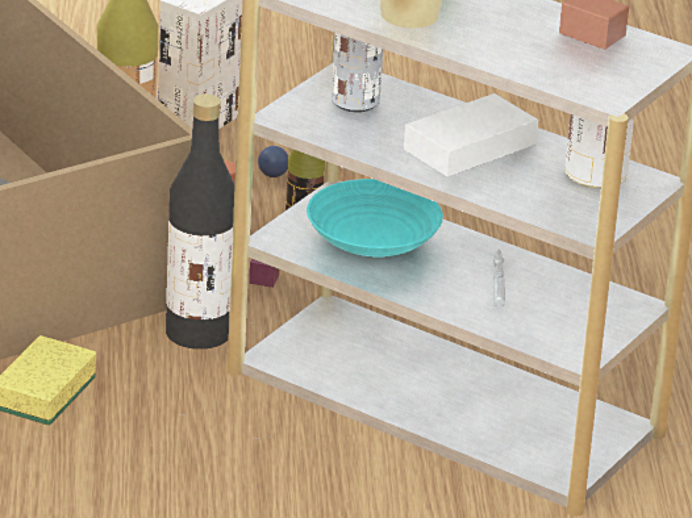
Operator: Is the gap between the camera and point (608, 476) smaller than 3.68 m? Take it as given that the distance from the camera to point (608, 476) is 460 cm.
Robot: no
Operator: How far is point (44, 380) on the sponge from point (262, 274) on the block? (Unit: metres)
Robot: around 0.48 m
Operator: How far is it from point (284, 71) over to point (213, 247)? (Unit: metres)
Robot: around 0.94 m
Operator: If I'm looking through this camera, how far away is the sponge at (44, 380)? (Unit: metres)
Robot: around 4.66 m
